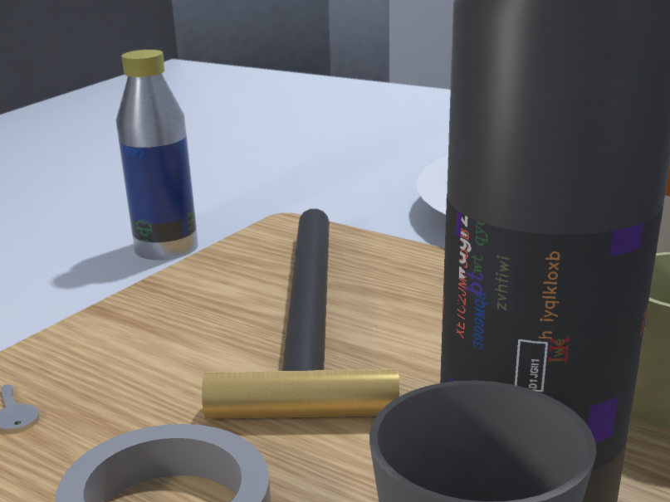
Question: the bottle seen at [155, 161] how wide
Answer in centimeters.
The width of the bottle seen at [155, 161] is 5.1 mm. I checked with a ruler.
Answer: Roughly 5.1 centimeters. The 5.1 mm figure must have the wrong number or unit.

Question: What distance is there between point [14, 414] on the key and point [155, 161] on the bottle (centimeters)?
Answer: 24.9 centimeters

